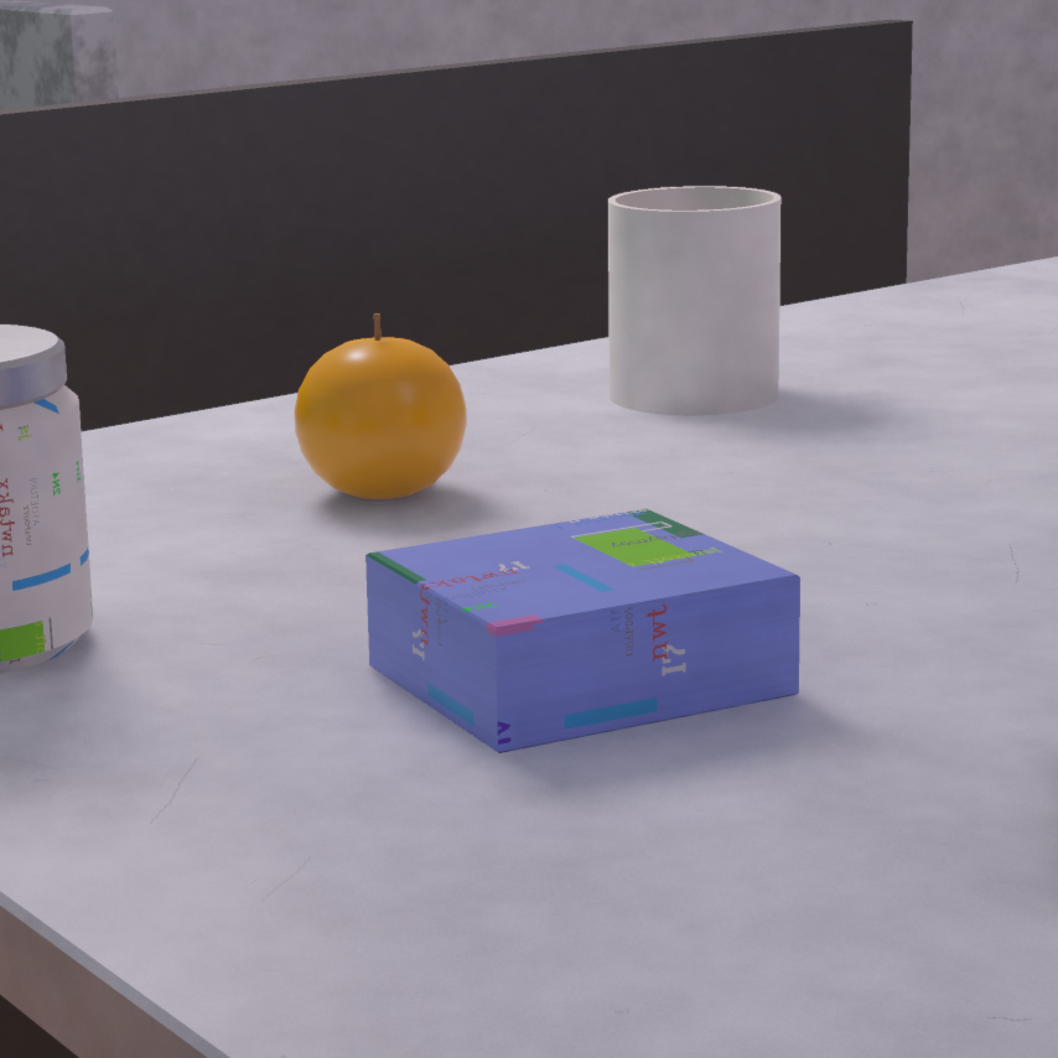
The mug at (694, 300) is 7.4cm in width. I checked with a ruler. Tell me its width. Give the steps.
Real size ≈ 7.4 cm, as given
Answer: 7.4 cm
